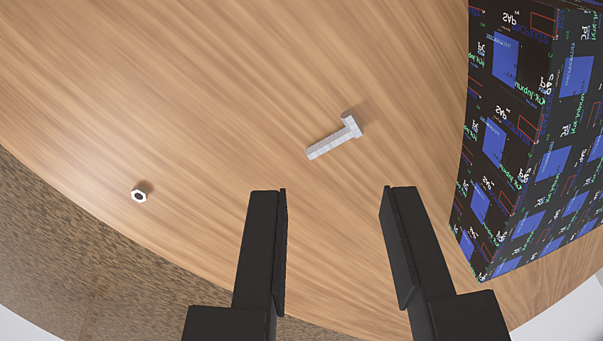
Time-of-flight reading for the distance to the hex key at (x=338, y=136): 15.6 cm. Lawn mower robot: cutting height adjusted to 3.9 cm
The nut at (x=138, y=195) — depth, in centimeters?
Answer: 17.4 cm
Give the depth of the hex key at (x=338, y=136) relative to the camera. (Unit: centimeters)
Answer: 15.6 cm
